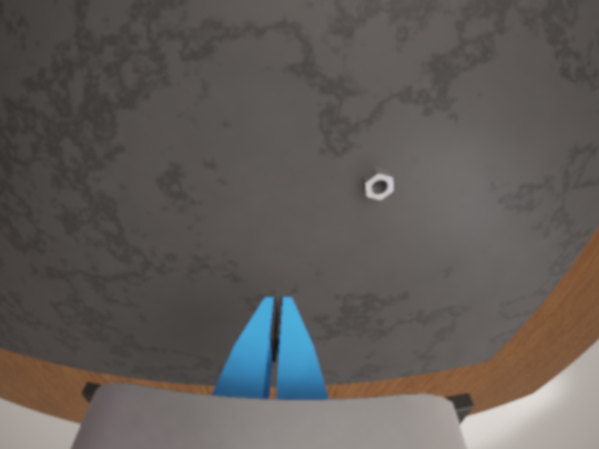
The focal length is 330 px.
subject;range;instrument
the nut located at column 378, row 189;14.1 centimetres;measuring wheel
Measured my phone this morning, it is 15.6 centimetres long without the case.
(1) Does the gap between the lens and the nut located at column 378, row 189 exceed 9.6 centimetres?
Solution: Yes
